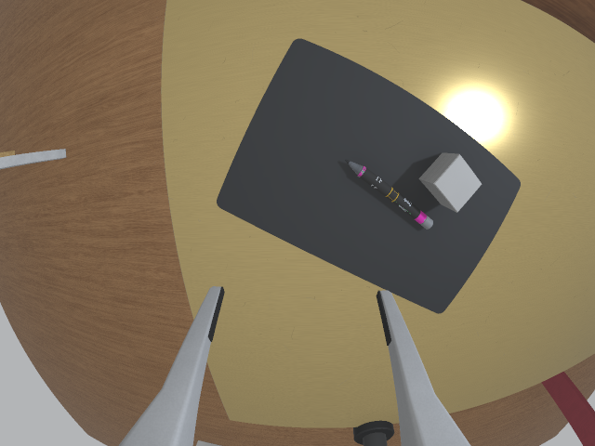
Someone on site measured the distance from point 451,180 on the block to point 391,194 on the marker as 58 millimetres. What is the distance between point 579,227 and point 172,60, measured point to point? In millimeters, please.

589 millimetres.

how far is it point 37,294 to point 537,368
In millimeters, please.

2693 millimetres.

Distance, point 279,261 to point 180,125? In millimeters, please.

179 millimetres.

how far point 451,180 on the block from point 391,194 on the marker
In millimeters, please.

58 millimetres.

